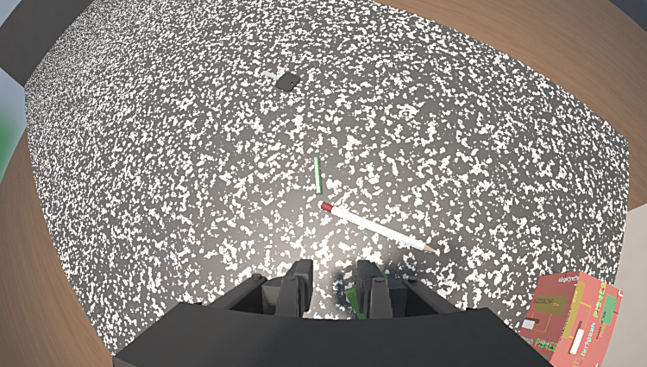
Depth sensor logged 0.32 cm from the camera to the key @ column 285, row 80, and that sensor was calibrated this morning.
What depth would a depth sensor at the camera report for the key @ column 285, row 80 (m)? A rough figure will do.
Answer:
It looks closer to 0.32 m, so I'd double-check that 0.32 cm.
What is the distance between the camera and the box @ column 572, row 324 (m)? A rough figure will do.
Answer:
roughly 0.13 m
